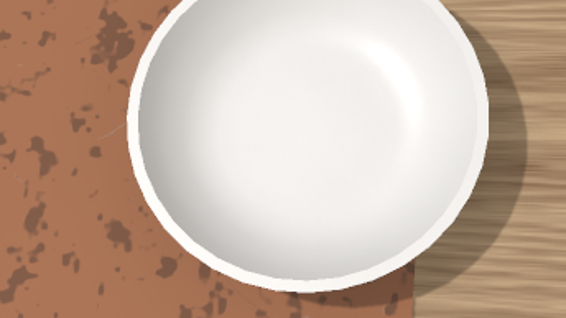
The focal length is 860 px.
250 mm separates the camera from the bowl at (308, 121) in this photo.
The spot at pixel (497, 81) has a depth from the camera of 255 mm.
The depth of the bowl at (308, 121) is 250 mm.
